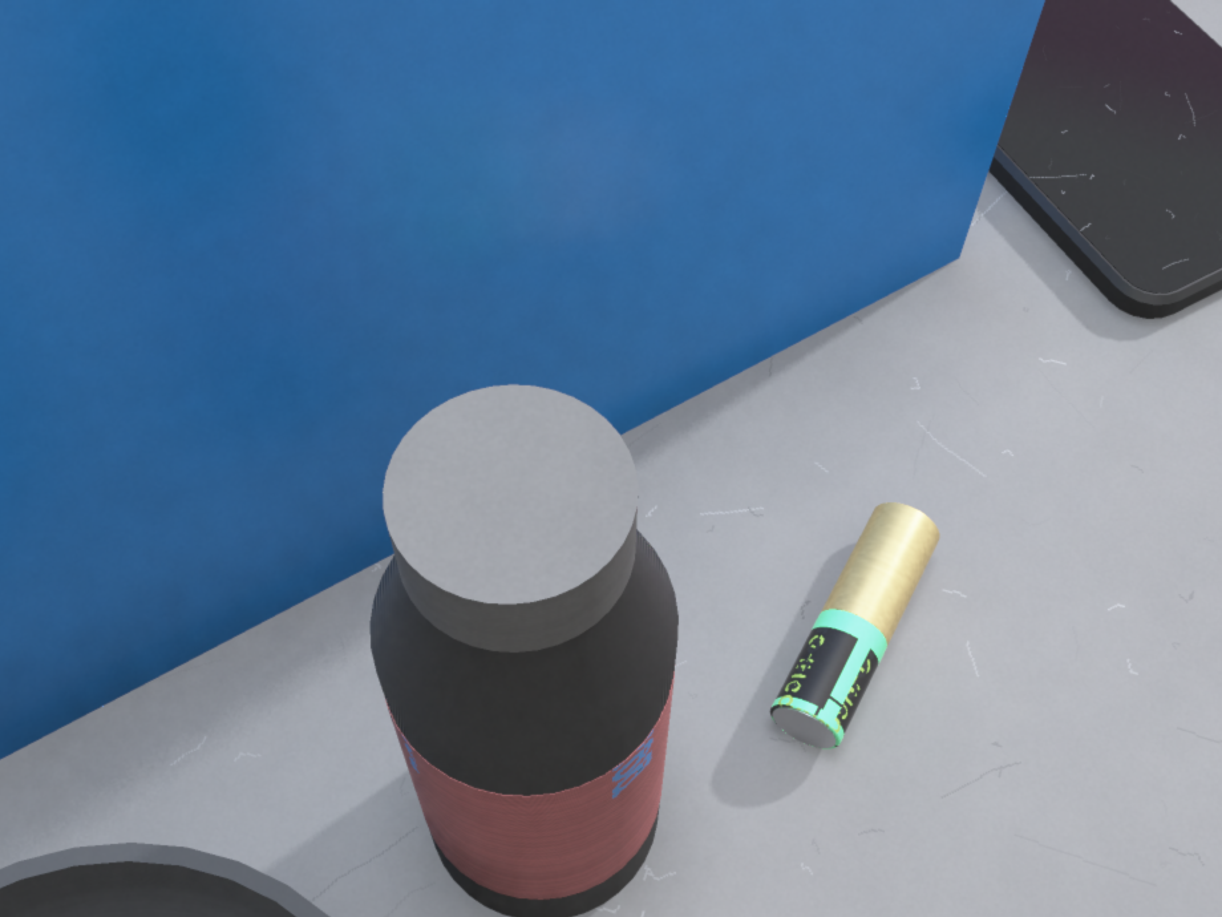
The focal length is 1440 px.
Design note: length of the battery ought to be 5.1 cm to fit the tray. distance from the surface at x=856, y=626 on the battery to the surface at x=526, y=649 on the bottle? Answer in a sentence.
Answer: From the surface at x=856, y=626 on the battery to the surface at x=526, y=649 on the bottle it is 11.4 cm.
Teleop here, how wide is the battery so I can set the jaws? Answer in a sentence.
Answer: The span of the battery from edge to edge is 1.4 cm.
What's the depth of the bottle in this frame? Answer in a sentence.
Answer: The bottle has a depth from the camera of 17.2 cm.
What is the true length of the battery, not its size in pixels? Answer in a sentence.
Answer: The overall length of the battery works out to 5.2 cm.
